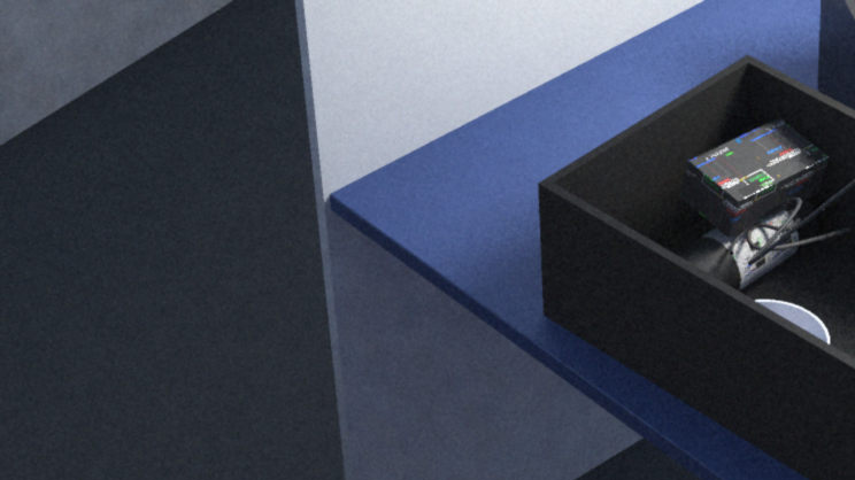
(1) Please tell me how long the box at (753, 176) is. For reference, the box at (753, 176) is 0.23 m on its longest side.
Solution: 0.23 m.
